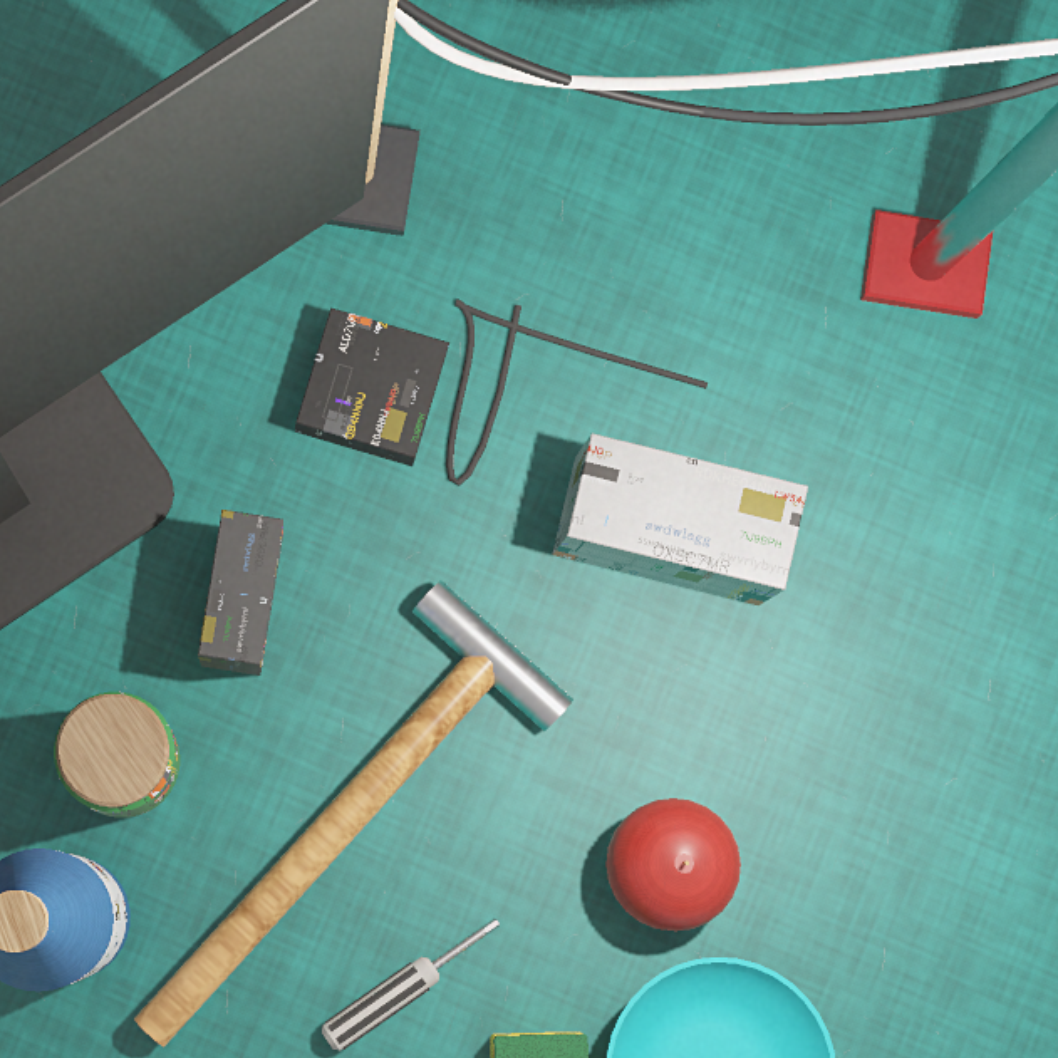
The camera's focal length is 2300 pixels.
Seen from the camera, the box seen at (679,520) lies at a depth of 137 cm.
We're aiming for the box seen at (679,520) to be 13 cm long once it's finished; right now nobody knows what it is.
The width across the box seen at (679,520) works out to 8 cm.
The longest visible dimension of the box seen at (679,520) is 14 cm.
